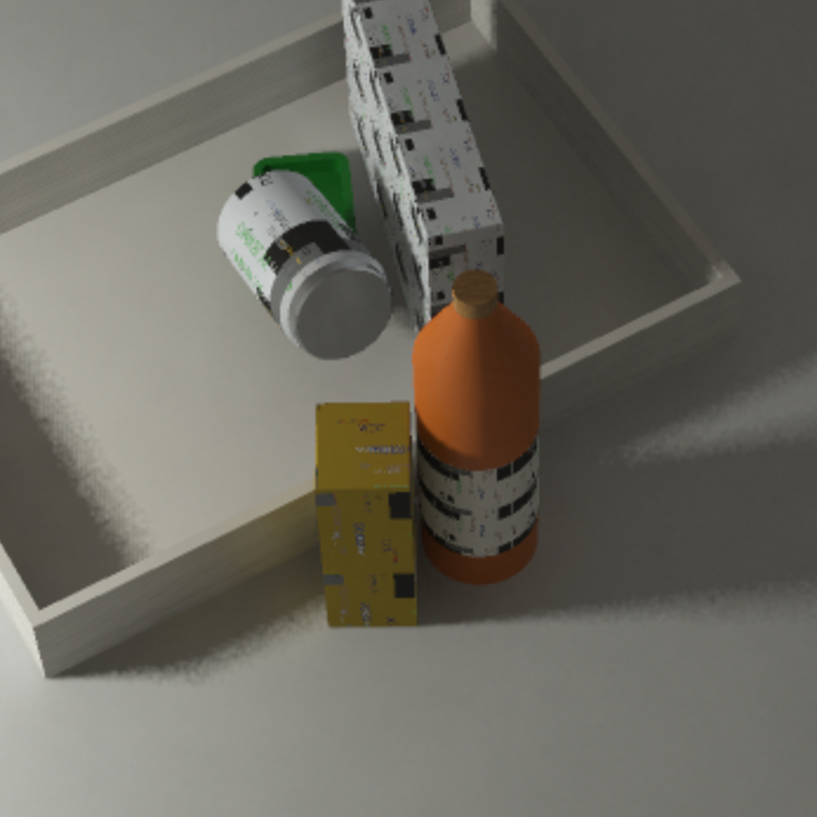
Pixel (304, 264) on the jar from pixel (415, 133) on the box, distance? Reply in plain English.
Somewhere around 0.13m.
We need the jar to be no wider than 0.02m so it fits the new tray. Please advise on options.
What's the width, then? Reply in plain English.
Approximately 0.09m.
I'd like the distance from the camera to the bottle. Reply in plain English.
2.08m or so.
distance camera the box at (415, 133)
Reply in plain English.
Looks like 2.24m.
